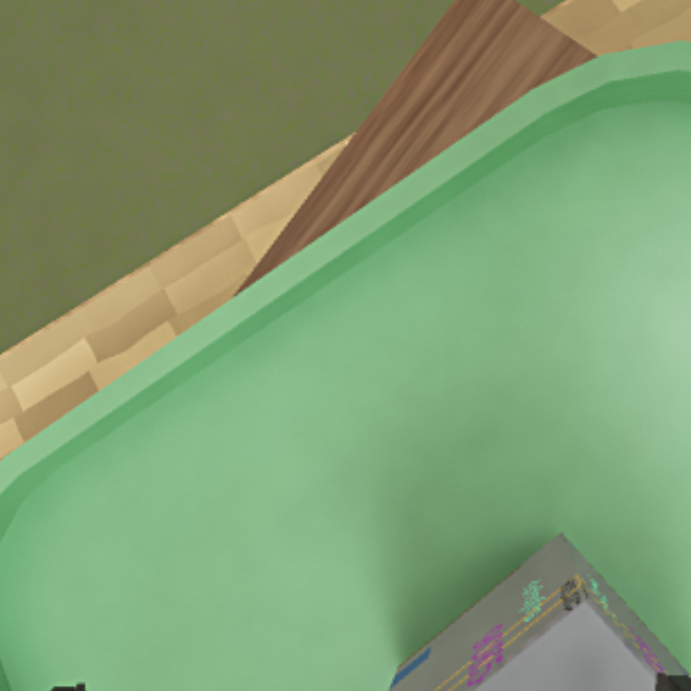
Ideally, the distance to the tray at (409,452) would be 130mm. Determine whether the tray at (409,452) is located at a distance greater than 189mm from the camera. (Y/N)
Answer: Y
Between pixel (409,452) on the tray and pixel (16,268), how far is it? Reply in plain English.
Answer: A straight line from pixel (409,452) on the tray to pixel (16,268) would be 1148mm long.
